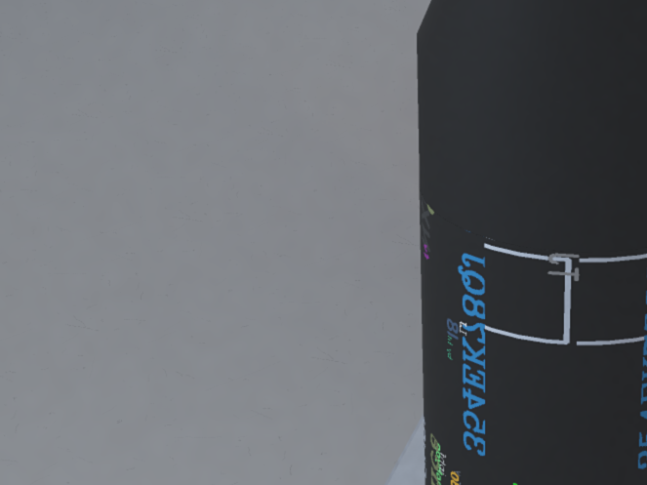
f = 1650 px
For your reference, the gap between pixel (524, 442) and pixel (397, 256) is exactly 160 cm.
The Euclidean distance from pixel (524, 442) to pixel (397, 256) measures 160 cm.
